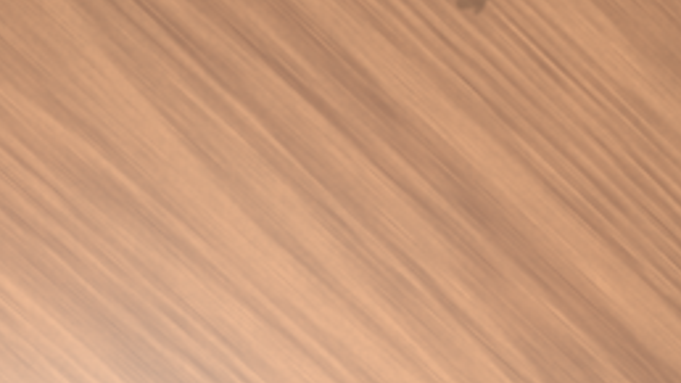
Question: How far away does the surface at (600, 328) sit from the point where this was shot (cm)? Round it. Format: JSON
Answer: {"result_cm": 15}

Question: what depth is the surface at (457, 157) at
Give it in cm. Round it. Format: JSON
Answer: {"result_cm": 15}

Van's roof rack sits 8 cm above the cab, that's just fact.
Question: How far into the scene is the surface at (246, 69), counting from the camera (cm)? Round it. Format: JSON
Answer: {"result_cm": 15}

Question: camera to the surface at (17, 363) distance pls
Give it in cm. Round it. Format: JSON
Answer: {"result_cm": 16}

